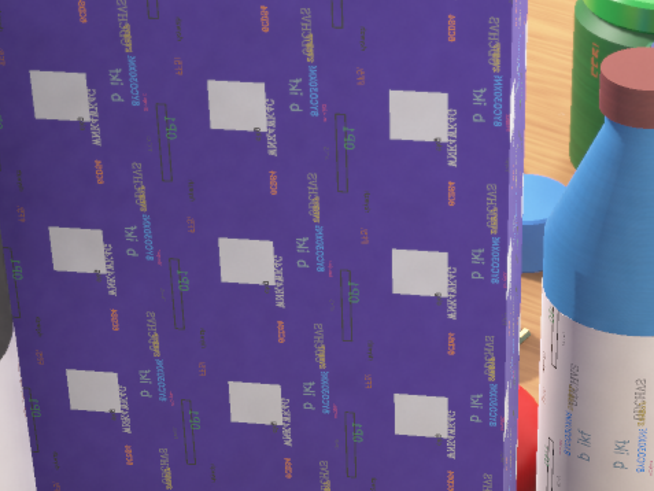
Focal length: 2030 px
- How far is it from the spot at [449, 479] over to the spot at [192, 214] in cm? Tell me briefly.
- It comes to 11.8 cm.
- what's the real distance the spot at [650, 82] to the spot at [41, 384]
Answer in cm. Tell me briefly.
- Approximately 21.2 cm.
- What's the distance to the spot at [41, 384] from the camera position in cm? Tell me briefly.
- Maybe 64.2 cm.
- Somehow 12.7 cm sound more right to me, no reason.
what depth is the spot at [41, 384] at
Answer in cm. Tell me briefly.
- That's 64.2 cm.
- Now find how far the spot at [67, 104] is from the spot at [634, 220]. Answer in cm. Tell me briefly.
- 17.7 cm
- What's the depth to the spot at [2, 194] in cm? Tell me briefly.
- Its depth is about 60.7 cm.
